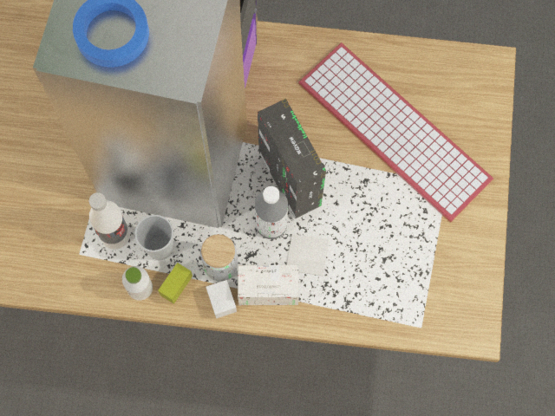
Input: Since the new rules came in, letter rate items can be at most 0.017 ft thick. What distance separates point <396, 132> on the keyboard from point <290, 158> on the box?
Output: 1.1 ft
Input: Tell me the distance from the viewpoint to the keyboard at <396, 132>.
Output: 7.4 ft
